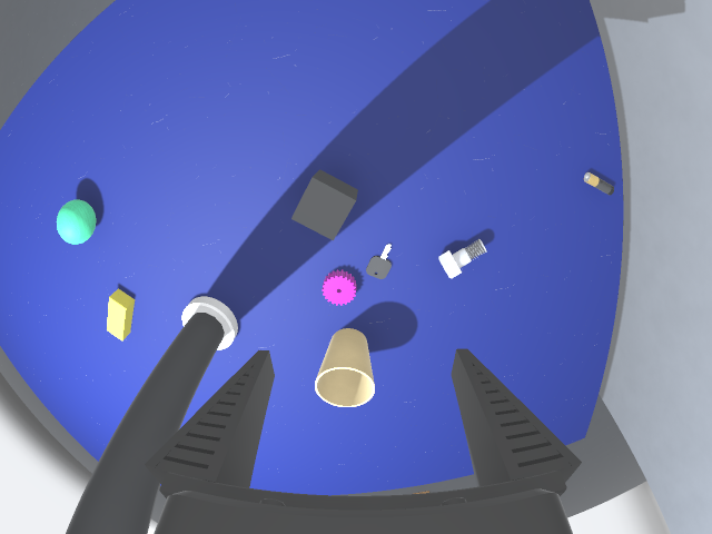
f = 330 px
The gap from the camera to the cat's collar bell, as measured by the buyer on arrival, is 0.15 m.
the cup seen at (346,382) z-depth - 0.44 m
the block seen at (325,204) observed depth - 0.33 m
